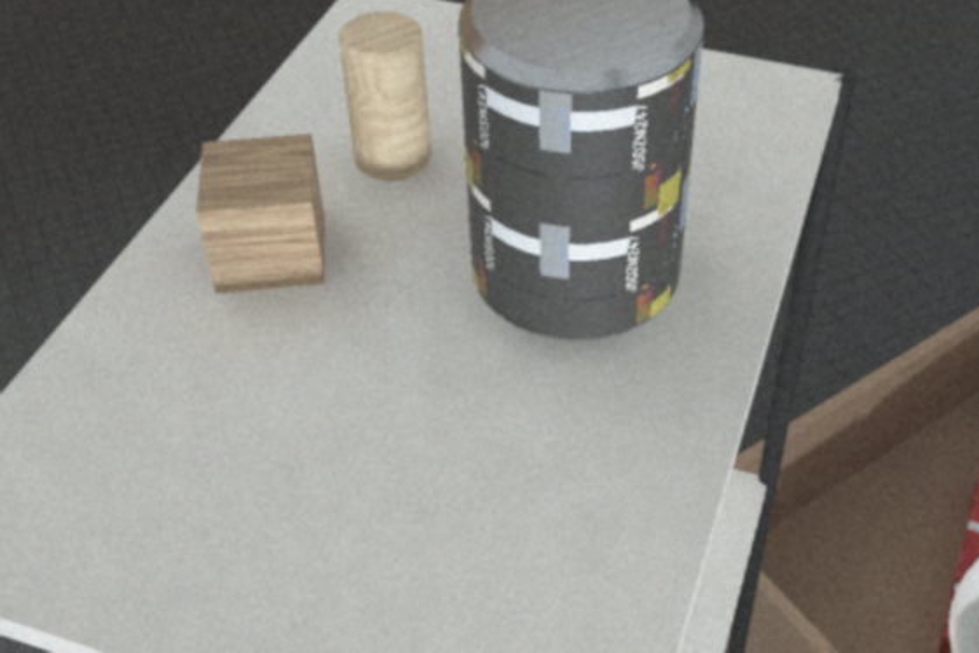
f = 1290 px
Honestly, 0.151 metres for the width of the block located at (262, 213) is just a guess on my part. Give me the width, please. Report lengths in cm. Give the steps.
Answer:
Depth ≈ 43.5 cm
Edges: (198, 218), (321, 208)
Span in the image = √((321 − 198)² + (218 − 208)²) = 123 px
Real span = depth × span in the image / focal length = 43.5 × 123 / 1290 = 4.1 cm
